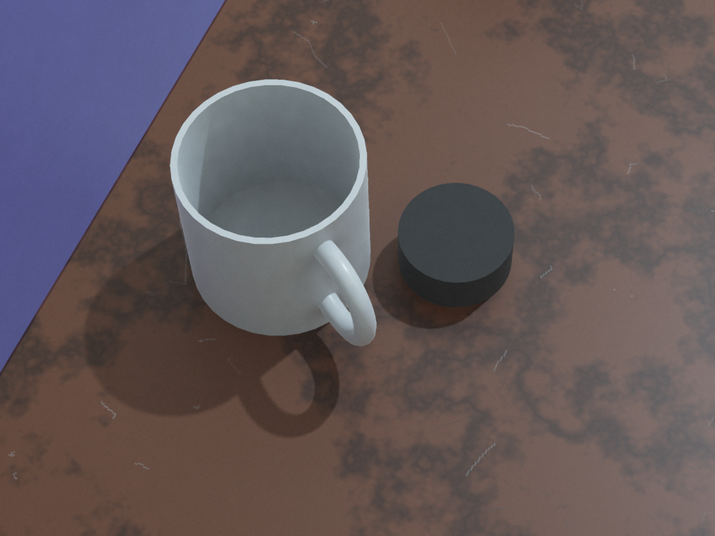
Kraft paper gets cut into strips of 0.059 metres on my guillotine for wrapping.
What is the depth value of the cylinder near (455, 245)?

Around 0.781 metres.

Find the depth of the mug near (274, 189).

Around 0.822 metres.

